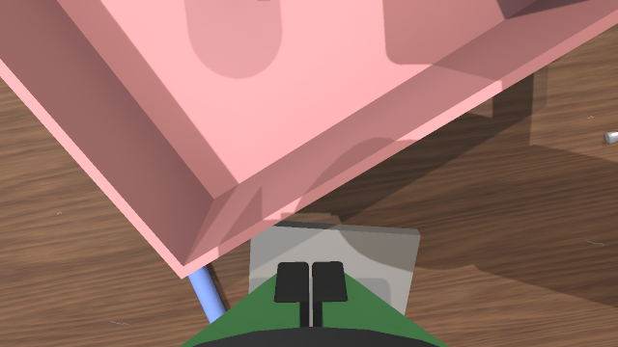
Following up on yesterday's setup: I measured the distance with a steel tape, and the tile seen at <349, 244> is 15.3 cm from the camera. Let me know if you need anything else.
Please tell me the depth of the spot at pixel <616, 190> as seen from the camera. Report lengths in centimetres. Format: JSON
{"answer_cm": 15.4}
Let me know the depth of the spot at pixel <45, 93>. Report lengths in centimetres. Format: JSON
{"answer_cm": 9.6}
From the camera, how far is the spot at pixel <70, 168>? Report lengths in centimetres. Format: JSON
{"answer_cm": 14.5}
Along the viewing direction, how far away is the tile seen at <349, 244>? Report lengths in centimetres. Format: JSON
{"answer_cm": 15.3}
